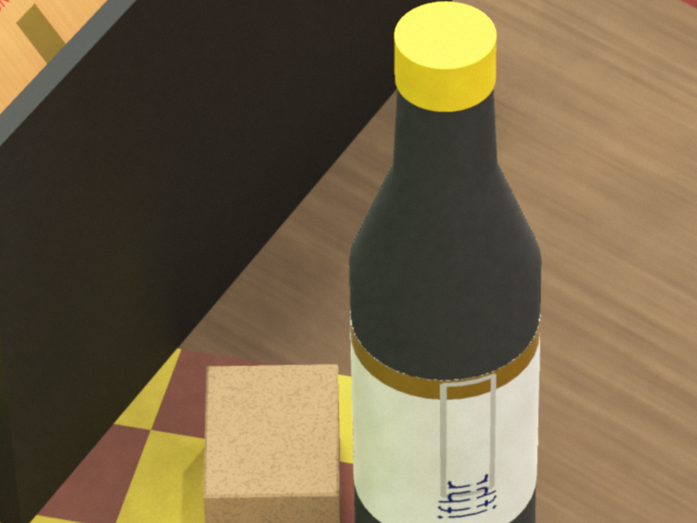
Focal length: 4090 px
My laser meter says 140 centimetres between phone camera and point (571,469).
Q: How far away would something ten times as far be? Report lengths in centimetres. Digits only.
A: 1400
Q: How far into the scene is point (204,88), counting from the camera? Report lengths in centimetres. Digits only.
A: 139
